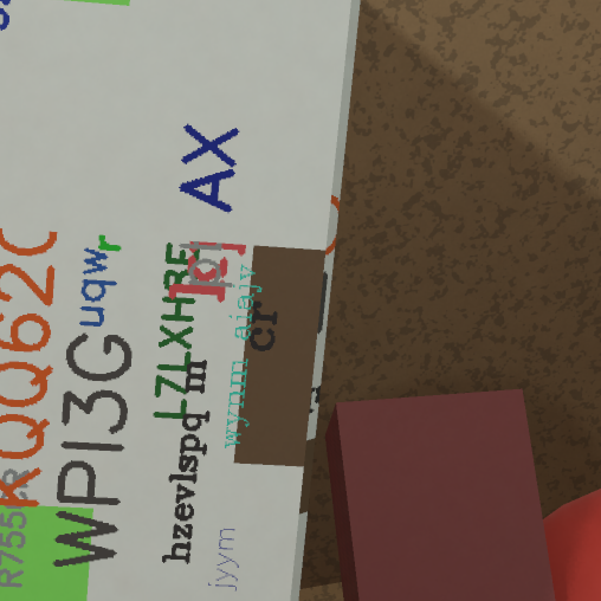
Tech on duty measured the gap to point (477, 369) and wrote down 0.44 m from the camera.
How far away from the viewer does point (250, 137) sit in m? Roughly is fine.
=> About 0.13 m
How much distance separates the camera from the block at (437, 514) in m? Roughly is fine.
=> About 0.3 m
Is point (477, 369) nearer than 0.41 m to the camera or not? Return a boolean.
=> False
